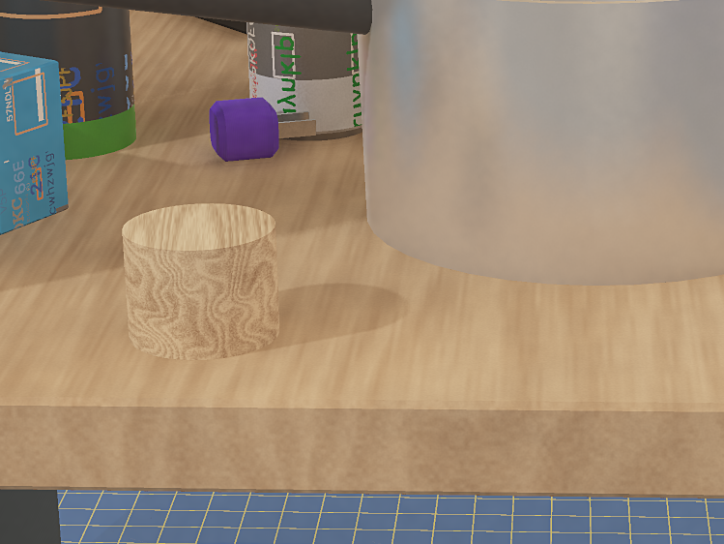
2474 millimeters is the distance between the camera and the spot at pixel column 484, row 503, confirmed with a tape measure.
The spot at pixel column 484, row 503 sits 2474 millimeters from the camera.
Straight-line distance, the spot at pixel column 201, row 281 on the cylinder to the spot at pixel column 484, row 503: 1882 millimeters.
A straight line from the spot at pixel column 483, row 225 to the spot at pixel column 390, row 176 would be 40 millimeters long.
